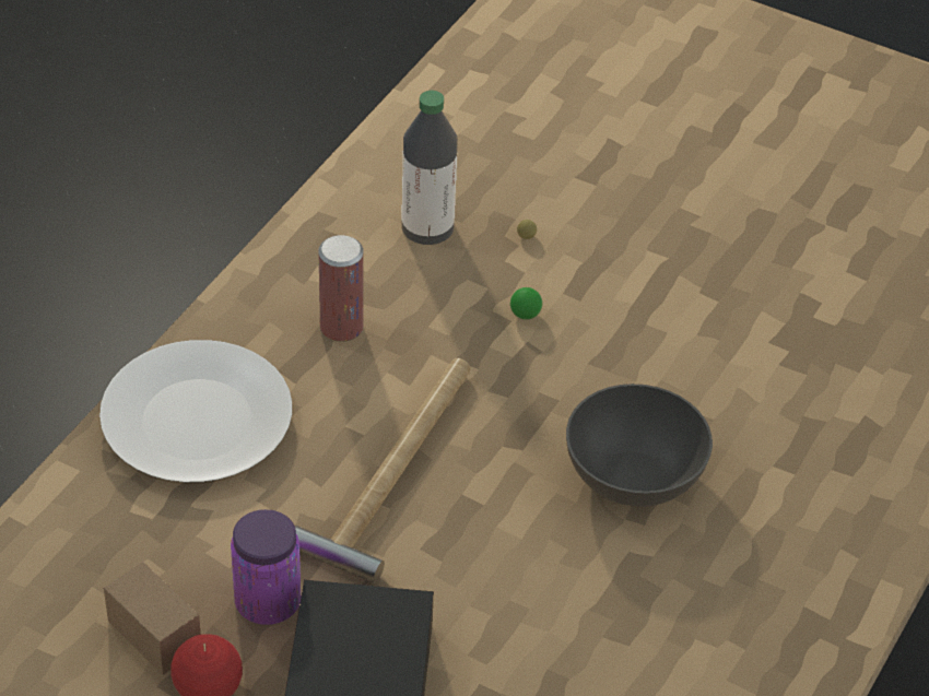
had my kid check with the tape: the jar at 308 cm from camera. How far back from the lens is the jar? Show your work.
Distance from the camera ~ 308.0 cm (given)
Answer: 308.0 cm
